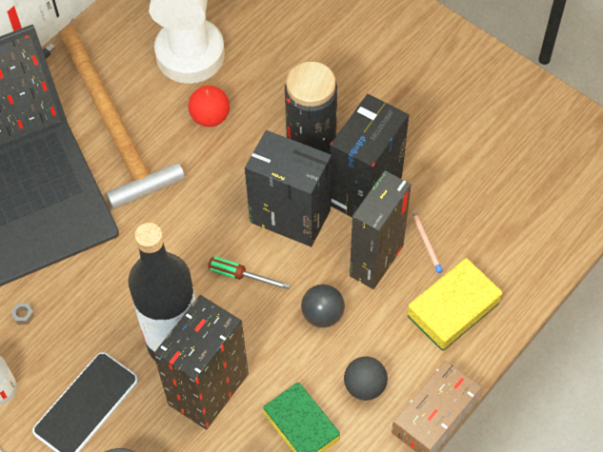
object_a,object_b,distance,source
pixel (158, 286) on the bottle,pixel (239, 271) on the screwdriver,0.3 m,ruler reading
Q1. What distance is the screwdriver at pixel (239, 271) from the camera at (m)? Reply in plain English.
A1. The camera sees the screwdriver at pixel (239, 271) at a depth of 2.13 m.

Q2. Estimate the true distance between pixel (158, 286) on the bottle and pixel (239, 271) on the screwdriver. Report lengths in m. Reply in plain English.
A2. In the real scene, pixel (158, 286) on the bottle and pixel (239, 271) on the screwdriver are separated by 0.3 m, point to point.

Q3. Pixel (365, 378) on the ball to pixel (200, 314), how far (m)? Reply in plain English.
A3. The direct distance between pixel (365, 378) on the ball and pixel (200, 314) works out to 0.29 m.

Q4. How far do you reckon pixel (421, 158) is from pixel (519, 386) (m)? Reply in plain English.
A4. In the real scene, pixel (421, 158) and pixel (519, 386) are separated by 1.19 m, point to point.

